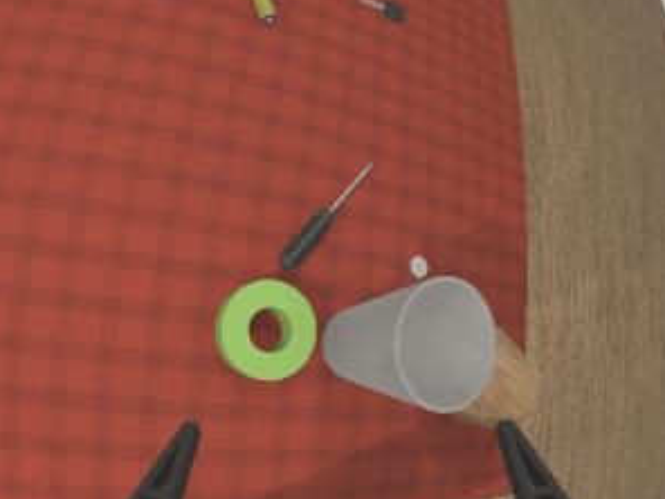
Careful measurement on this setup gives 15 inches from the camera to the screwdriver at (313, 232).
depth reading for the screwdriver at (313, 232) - 15 inches
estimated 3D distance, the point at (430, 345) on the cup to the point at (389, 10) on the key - 15 inches
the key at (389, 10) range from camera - 19 inches
